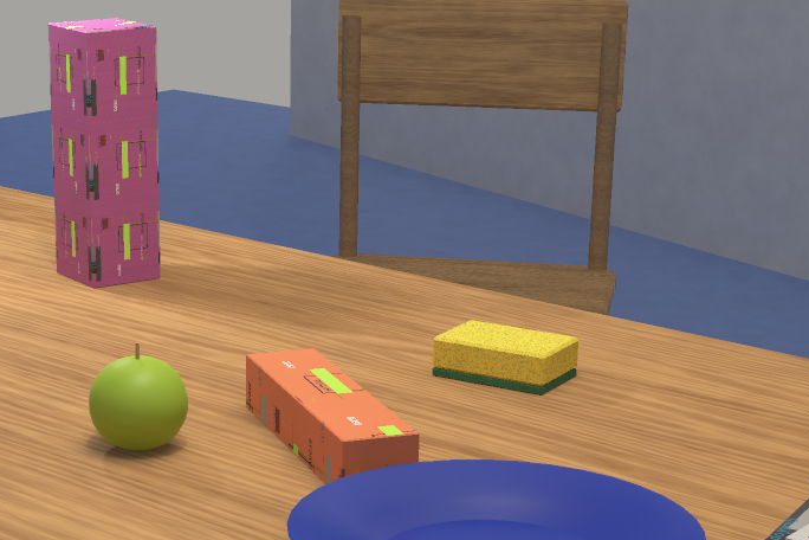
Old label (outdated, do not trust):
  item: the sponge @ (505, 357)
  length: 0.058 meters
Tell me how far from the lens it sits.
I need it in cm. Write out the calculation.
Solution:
Actual span ≈ 9.8 cm
Edges: (433, 345), (574, 369)
Span in pixels = √((574 − 433)² + (369 − 345)²) = 143 px
Focal length ≈ 2050 px
Depth = focal length × actual span / span in pixels = 2050 × 9.8 / 143 = 140.5 cm
